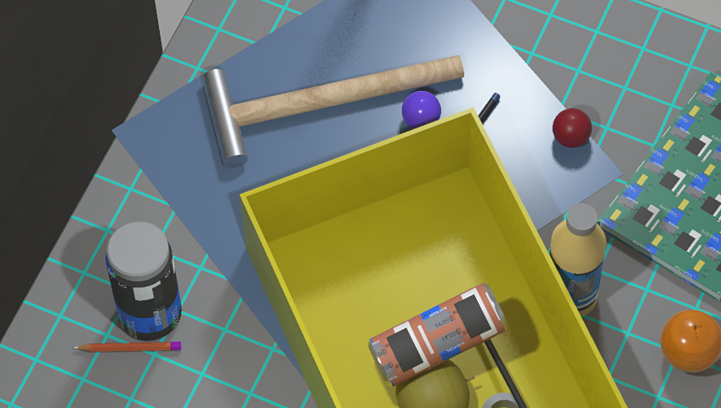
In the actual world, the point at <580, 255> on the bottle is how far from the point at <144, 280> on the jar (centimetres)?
around 43 cm

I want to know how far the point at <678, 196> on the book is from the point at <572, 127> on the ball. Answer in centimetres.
around 13 cm

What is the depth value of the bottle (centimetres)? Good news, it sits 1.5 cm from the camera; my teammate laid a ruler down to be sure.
About 253 cm, going by the photo. Is 1.5 cm a typo?

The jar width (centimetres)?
around 7 cm

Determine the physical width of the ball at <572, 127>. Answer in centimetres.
around 4 cm

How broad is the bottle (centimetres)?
around 5 cm

